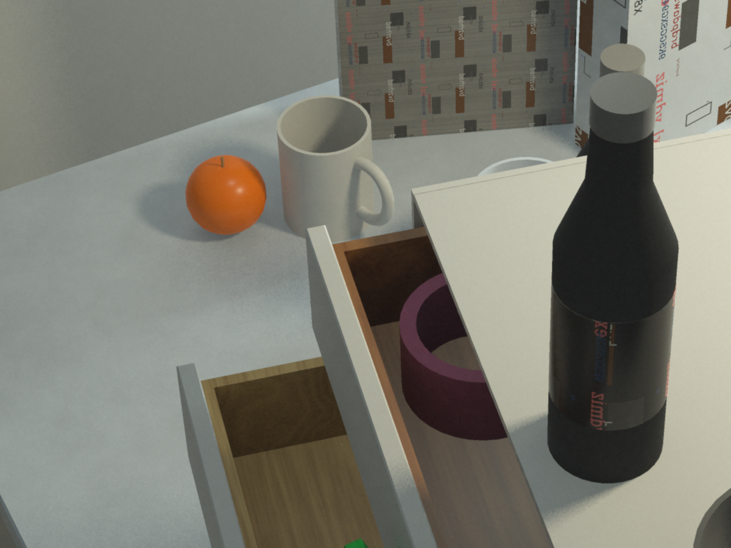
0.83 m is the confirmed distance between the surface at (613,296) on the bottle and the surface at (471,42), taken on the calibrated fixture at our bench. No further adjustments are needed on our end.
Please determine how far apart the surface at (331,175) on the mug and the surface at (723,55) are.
0.351 m

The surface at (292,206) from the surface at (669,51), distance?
0.33 m

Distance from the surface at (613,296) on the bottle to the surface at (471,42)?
0.83 m

